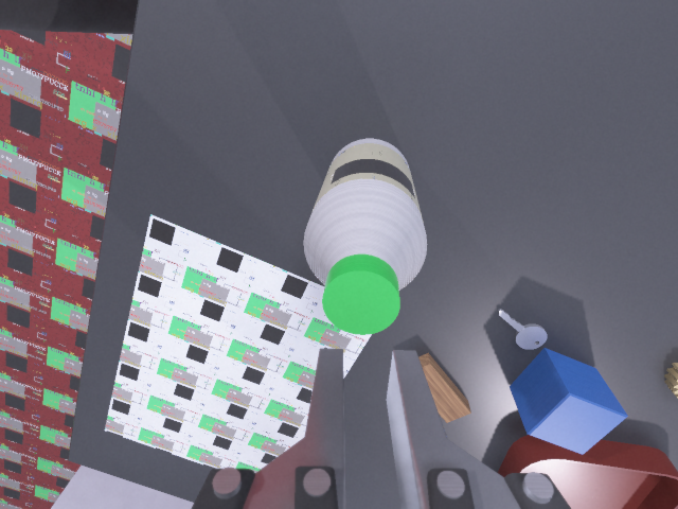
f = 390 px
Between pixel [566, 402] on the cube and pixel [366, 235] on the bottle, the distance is 10 inches.
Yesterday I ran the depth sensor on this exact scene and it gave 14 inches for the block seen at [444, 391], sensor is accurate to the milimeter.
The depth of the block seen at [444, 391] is 14 inches.
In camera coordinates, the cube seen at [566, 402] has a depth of 12 inches.
